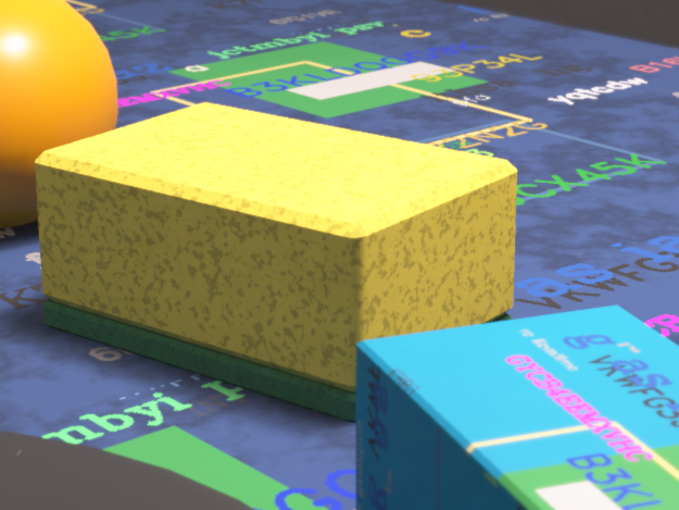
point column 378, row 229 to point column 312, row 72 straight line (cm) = 28.9
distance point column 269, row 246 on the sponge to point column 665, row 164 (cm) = 19.7
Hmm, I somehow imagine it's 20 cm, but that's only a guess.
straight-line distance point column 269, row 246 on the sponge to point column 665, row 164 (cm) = 19.7
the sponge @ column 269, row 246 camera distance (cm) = 34.6
